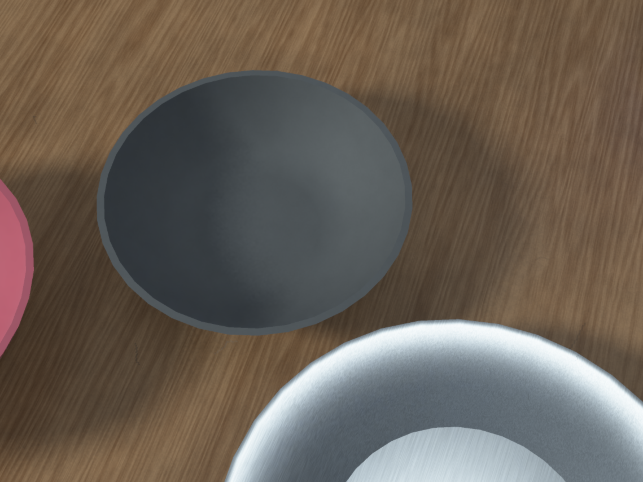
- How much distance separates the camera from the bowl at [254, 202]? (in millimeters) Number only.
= 405
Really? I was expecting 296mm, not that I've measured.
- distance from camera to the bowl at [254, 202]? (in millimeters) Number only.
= 405
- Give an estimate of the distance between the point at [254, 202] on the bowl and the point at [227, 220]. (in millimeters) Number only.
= 15
